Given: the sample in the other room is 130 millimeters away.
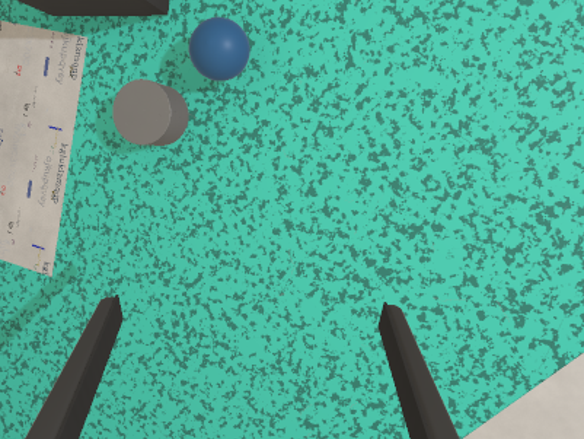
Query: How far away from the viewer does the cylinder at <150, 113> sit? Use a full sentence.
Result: Measured from the camera, the cylinder at <150, 113> is 290 millimeters away.
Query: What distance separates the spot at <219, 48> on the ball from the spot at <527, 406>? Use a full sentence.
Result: Going straight from the spot at <219, 48> on the ball to the spot at <527, 406> covers 1224 millimeters.
